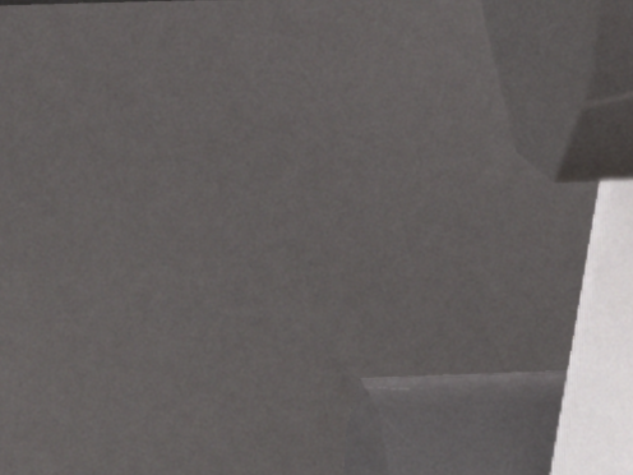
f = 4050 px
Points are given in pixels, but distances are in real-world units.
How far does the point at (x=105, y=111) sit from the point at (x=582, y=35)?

599 mm

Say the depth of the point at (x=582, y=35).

245 mm

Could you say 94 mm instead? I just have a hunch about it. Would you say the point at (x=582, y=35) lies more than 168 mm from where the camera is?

Yes

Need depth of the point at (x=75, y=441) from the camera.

742 mm

